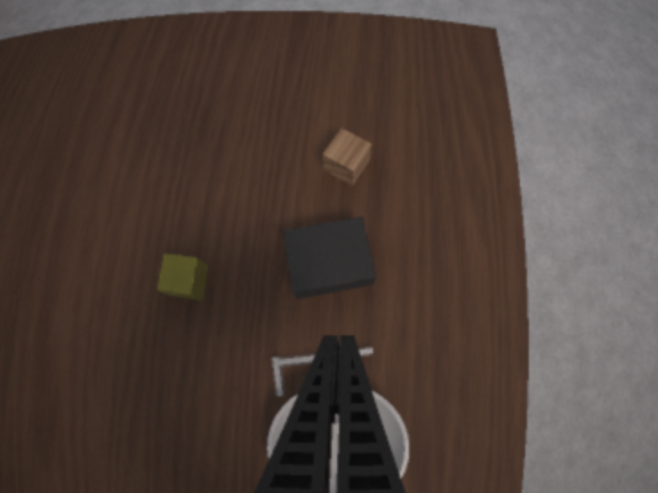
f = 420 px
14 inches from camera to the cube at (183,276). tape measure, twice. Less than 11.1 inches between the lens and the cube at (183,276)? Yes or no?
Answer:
No.
